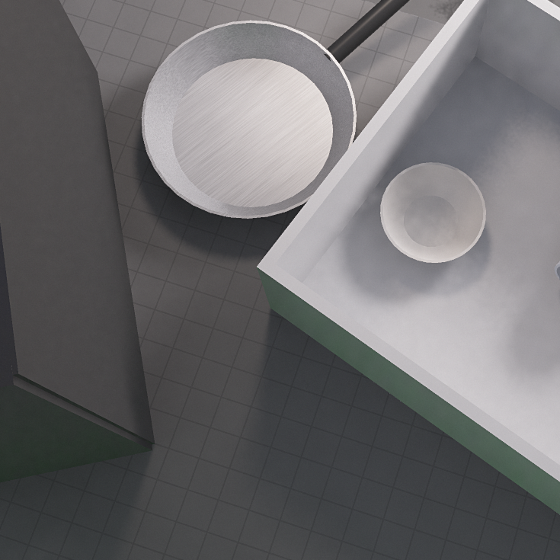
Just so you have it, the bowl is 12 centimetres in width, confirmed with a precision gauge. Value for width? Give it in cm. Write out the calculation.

Physical span ≈ 12.0 cm (your figure)
So the width is 12.0 cm.
